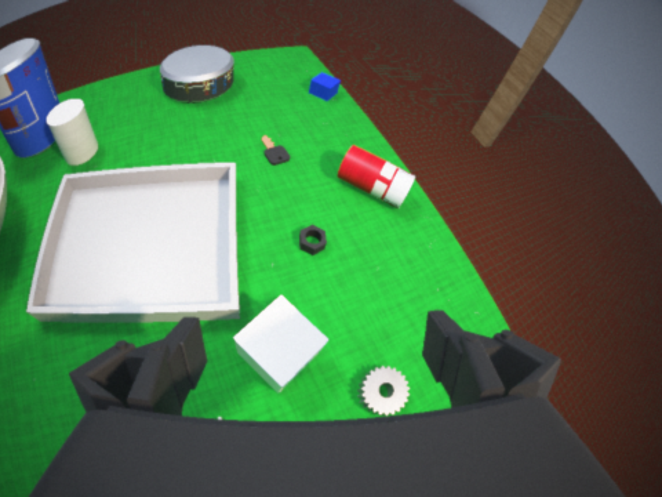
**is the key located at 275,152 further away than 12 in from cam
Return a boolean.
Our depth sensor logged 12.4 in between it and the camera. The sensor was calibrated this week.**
True.

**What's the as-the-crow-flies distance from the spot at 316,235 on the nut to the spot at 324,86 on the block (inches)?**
8 in.

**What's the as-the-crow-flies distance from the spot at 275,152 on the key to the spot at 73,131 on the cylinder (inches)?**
8 in.

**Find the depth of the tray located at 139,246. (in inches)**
9.3 in.

